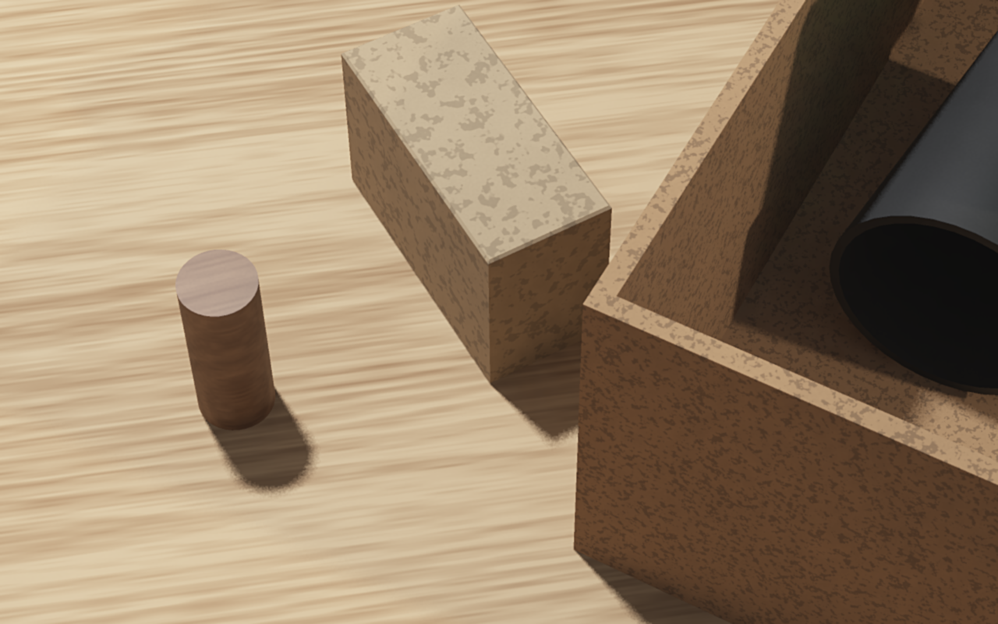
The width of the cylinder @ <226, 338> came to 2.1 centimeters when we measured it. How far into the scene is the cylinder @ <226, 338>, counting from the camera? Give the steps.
Physical size = 2.1 cm (your figure)
Endpoints: (187, 346), (266, 333)
Size in the image = sqrt((266 - 187)^2 + (346 - 333)^2) = 80 px
Focal length: about 2400 px
Distance = focal length * physical size / size in the image = 2400 * 2.1 / 80 = 63.0 cm
